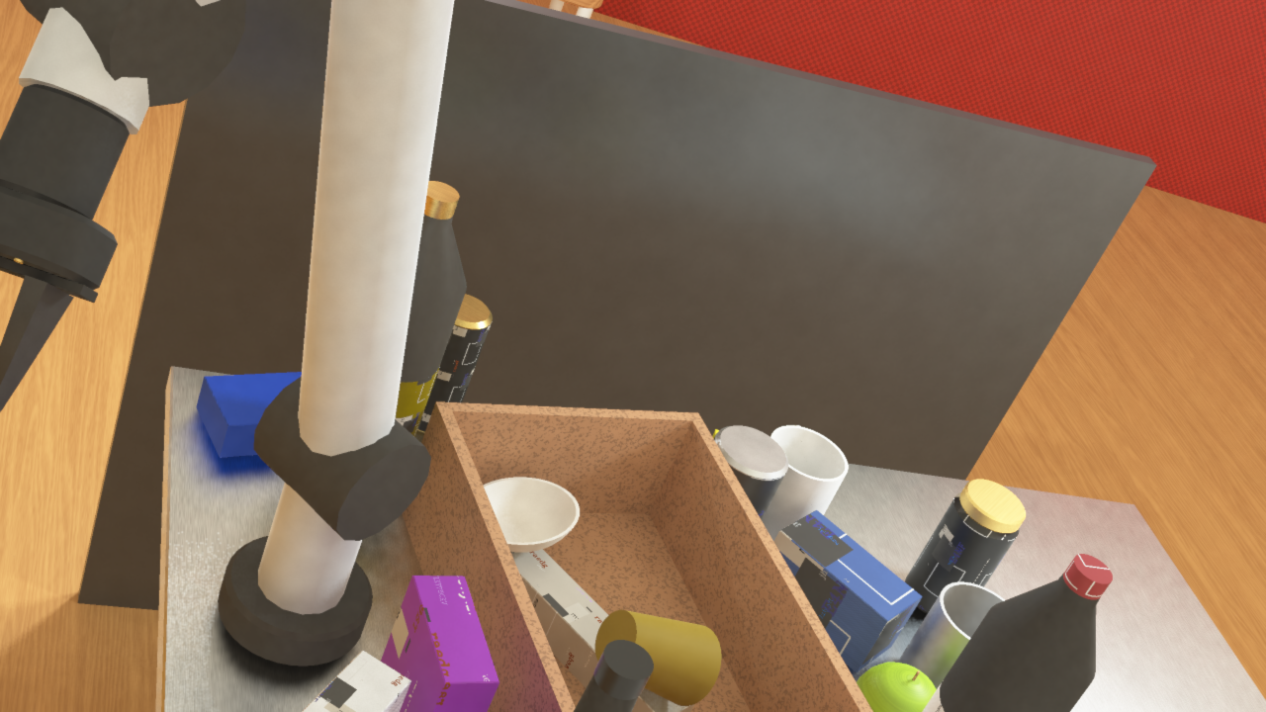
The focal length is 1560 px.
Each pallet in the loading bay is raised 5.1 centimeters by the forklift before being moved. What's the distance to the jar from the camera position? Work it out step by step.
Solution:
Real span ≈ 14.3 cm
Edge pixels: (925, 611), (1004, 487)
Span in pixels = √((1004 − 925)² + (611 − 487)²) = 147 px
Depth = focal length × real span ÷ span in pixels = 1560 × 14.3 ÷ 147 = 151.8 cm
